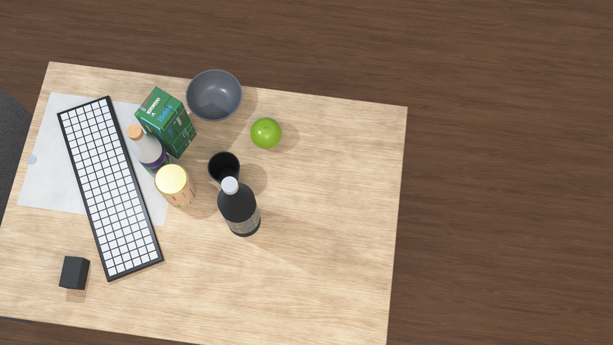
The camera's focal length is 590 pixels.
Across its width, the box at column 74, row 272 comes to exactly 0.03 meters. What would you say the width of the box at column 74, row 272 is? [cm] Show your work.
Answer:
Physical size = 3.0 cm (given)
No estimate is needed, so the answer is 3.0 cm.
